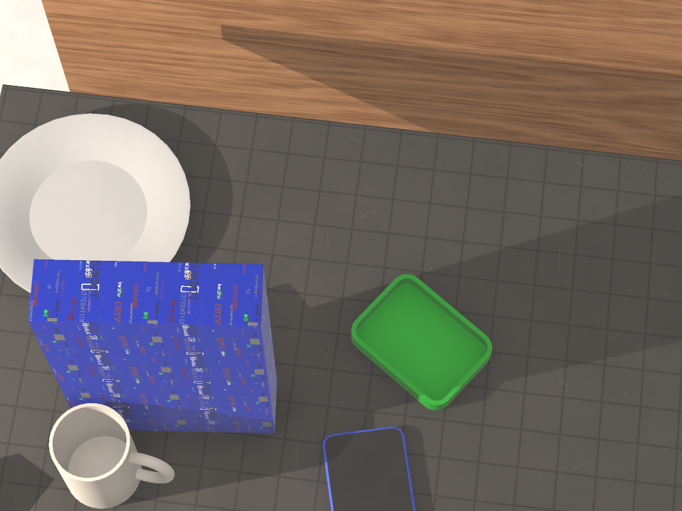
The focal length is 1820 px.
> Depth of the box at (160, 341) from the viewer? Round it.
~1.4 m.
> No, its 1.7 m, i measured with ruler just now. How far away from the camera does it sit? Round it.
1.7 m.
